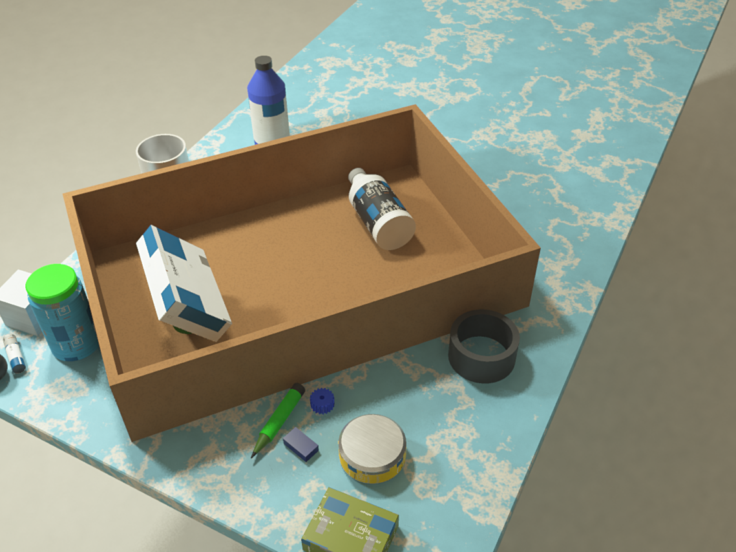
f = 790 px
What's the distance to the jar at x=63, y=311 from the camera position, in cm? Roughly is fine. around 105 centimetres
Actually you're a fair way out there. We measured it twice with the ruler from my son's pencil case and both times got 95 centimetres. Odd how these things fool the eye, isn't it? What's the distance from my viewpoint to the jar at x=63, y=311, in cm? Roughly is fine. 95 centimetres
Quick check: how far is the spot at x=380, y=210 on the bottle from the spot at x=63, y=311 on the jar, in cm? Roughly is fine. around 45 centimetres
